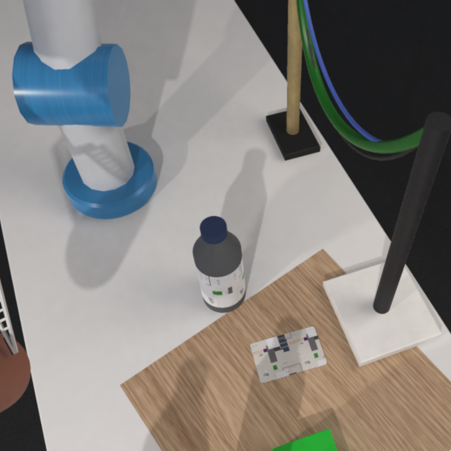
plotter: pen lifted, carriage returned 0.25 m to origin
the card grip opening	0.052 m
